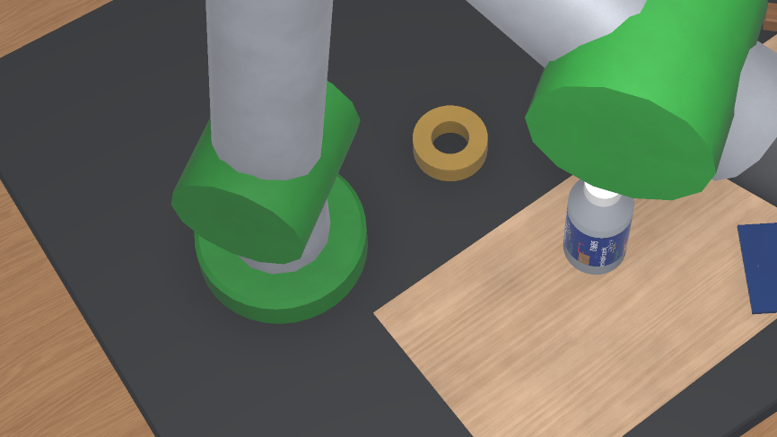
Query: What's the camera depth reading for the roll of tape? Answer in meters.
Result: 1.43 meters
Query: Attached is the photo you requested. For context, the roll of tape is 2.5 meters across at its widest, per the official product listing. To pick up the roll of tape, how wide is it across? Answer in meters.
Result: About 0.06 meters, going by the photo. Is 2.5 meters a typo?
